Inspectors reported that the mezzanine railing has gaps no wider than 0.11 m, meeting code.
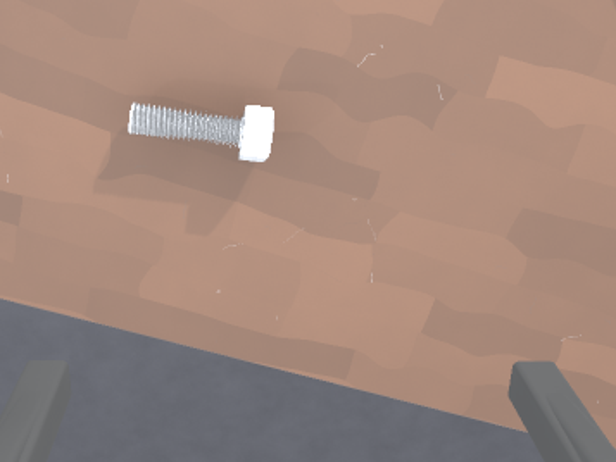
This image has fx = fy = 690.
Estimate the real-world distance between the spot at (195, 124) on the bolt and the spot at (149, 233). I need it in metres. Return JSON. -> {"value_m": 0.06}
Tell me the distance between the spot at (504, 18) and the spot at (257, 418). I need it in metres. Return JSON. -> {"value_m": 1.16}
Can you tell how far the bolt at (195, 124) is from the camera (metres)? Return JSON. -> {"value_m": 0.24}
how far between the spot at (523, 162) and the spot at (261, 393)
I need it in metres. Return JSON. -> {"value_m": 1.08}
